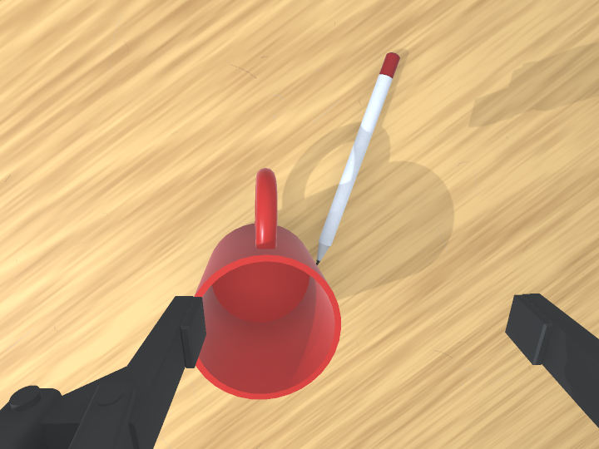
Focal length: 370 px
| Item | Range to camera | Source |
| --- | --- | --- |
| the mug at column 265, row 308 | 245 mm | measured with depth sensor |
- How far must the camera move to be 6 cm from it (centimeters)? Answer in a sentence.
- That comes to 18.5 cm.
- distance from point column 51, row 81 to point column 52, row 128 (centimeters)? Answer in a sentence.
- I get 2.6 cm.
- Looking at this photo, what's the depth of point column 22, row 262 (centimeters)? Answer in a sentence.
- The depth is 22.4 cm.
